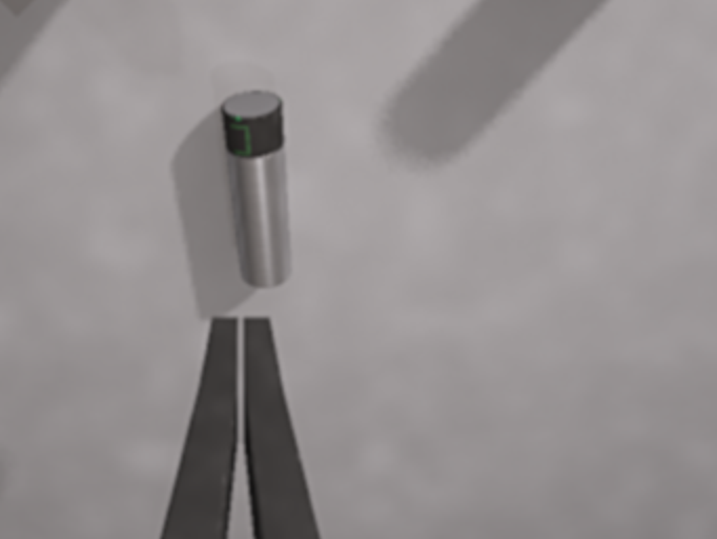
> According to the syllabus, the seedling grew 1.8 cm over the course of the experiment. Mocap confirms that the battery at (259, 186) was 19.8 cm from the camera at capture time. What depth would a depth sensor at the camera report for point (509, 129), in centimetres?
21.7cm
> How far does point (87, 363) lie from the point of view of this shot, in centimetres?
26.5cm
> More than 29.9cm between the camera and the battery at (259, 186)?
Nope
